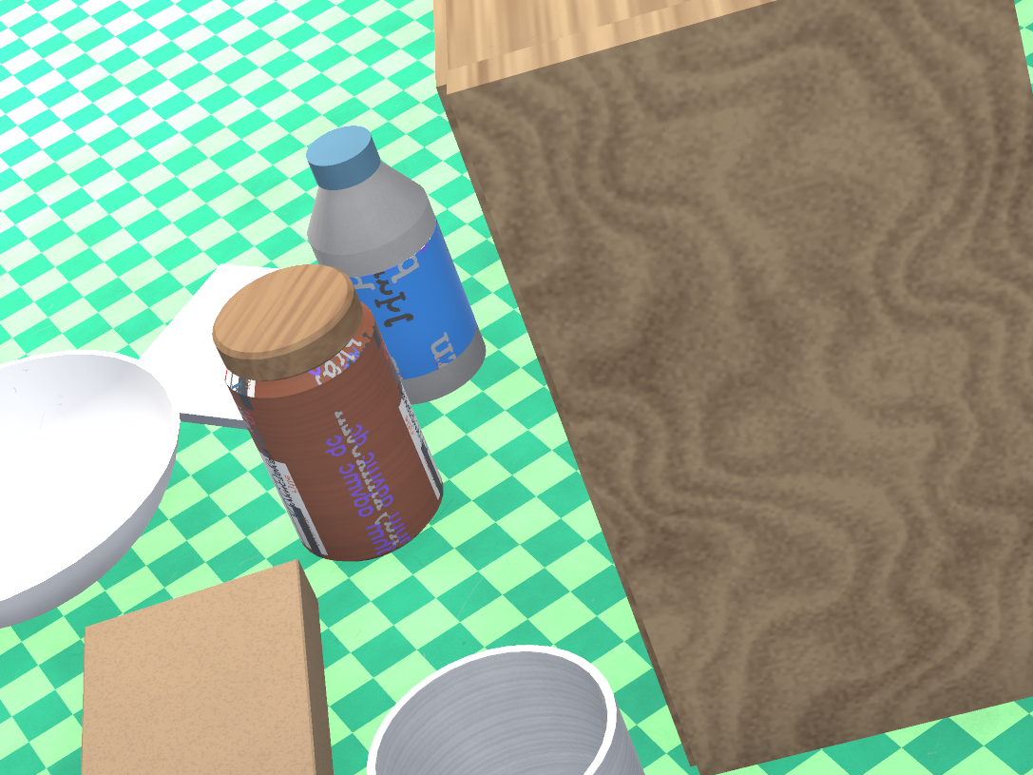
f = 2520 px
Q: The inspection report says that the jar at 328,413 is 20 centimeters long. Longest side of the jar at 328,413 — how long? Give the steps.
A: True size = 20.0 cm (from the question)
So the length is 20.0 cm.
